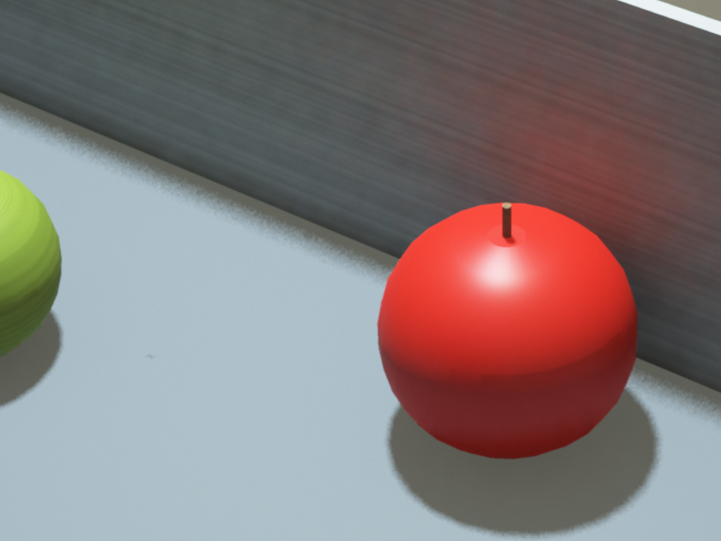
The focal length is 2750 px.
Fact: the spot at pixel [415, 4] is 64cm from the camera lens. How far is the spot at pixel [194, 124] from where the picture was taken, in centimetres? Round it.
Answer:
approx. 71cm
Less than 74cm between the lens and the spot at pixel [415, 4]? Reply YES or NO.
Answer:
YES
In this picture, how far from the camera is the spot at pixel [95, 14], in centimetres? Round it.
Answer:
approx. 71cm
